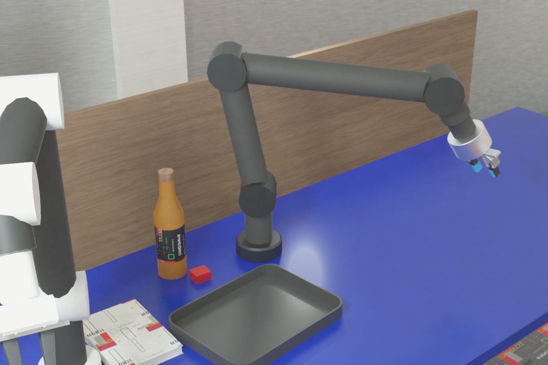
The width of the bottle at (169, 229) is 0.06 metres.
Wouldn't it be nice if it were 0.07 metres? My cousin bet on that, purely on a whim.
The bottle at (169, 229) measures 0.06 metres across.
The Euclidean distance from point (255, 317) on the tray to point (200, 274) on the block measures 0.17 metres.
